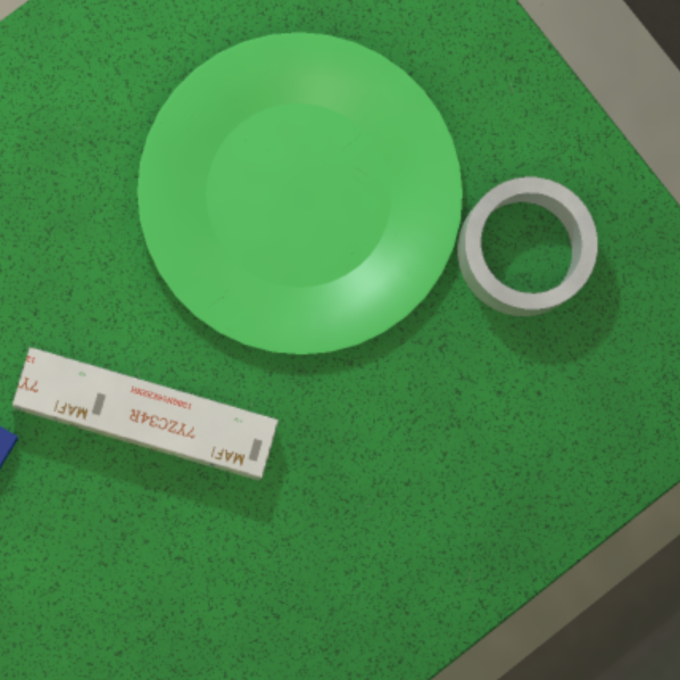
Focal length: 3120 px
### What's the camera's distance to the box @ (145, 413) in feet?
The box @ (145, 413) sits about 7.5 ft away.

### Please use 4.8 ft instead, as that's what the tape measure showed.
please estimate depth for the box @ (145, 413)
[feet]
The camera is 4.8 ft from the box @ (145, 413).

